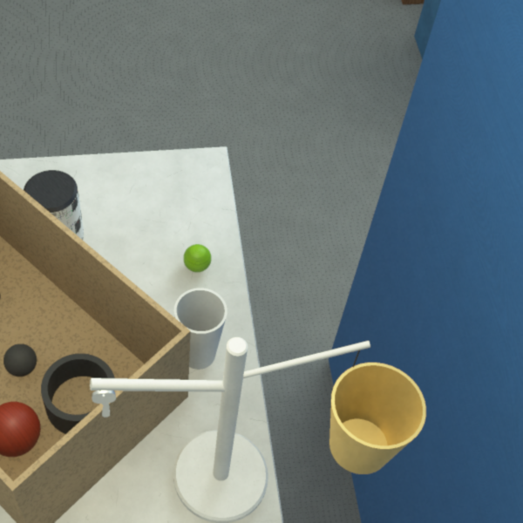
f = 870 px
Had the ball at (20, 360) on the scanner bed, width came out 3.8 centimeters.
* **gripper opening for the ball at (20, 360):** 3.8 centimeters.
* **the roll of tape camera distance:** 104.8 centimeters.
